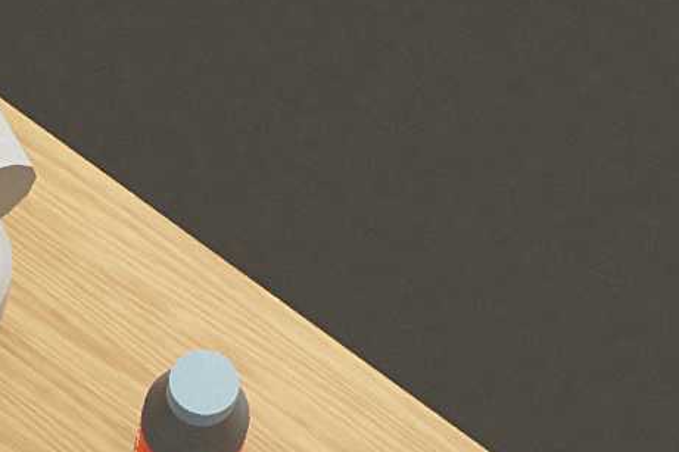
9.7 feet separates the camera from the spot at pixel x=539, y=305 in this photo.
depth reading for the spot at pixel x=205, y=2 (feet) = 9.9
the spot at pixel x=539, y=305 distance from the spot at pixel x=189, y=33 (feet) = 0.8
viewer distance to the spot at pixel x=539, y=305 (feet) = 9.7
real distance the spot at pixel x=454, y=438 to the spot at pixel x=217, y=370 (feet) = 0.5
